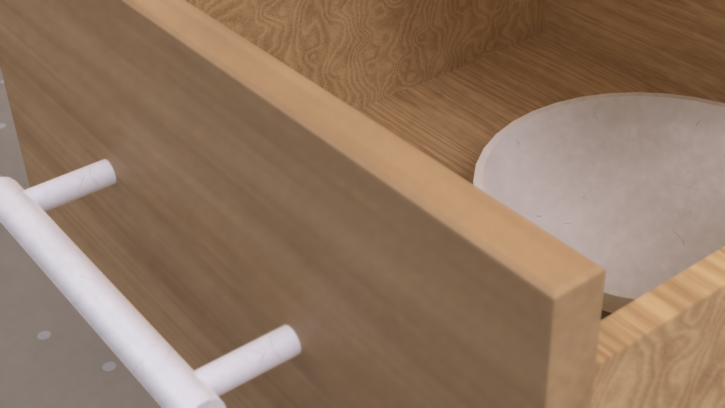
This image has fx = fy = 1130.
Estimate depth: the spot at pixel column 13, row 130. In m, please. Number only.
0.787
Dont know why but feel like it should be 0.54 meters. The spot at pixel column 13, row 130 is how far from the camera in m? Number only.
0.787
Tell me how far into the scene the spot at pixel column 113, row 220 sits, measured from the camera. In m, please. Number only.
0.353
